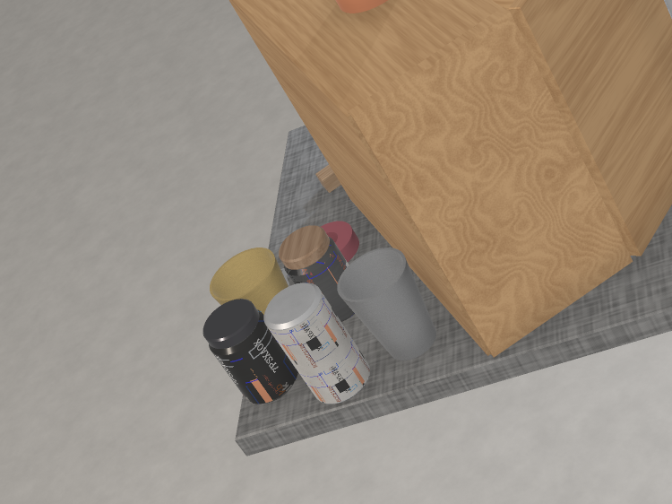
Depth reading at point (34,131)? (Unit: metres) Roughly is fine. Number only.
4.5

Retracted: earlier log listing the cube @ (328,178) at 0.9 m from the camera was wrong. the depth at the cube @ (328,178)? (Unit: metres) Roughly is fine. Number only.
1.9

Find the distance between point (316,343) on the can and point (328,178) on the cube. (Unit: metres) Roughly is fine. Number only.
0.4

